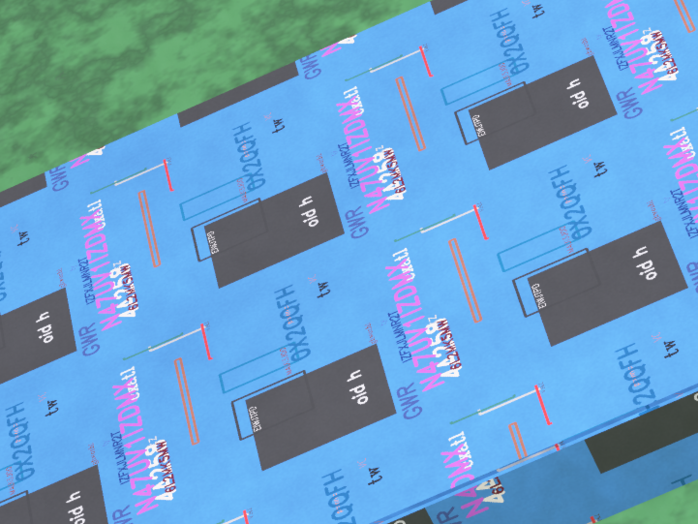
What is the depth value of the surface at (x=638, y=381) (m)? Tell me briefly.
0.75 metres from the camera.

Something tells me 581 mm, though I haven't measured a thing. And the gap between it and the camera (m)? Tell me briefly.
Estimated at 0.75 metres.

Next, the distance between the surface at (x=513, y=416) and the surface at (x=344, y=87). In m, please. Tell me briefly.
The distance is about 0.133 metres.

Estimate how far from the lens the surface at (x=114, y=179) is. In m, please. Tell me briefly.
Depth: 0.872 metres.

